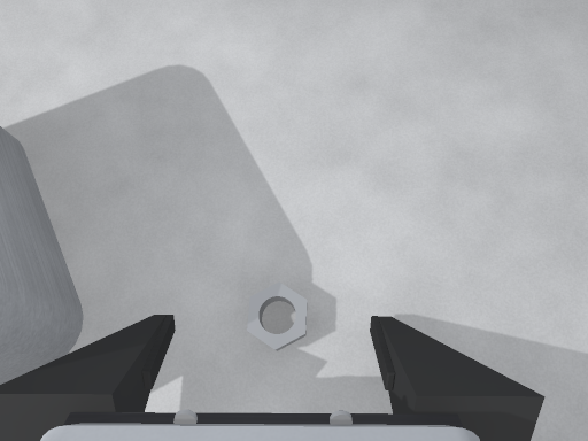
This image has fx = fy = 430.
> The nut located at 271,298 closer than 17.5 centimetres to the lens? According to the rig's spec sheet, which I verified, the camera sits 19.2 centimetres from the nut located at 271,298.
no
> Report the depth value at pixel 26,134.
23.9 centimetres
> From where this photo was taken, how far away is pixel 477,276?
20.4 centimetres
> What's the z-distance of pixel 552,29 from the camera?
25 centimetres
